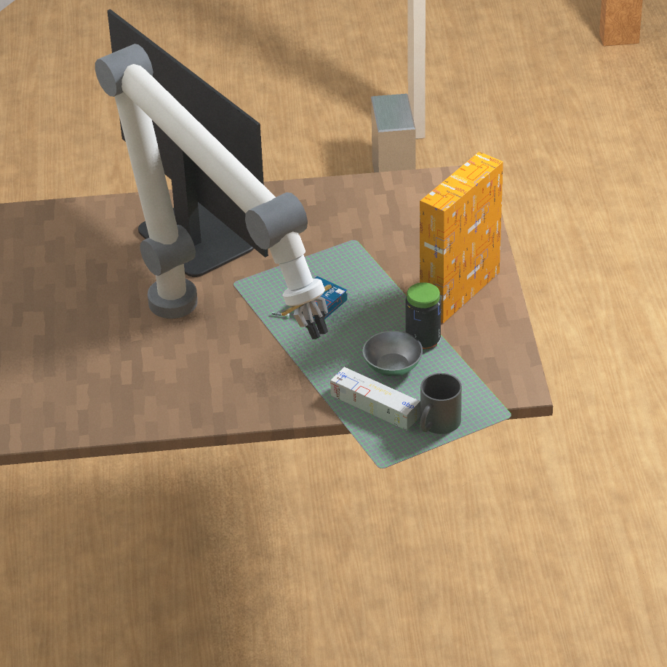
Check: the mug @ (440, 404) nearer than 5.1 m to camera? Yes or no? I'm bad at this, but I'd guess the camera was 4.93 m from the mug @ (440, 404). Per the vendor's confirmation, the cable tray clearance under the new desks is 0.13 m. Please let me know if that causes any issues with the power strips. Yes
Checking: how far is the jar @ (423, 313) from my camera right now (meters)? 4.02 m
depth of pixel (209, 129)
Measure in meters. 4.1 m
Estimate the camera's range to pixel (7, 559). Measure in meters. 4.81 m
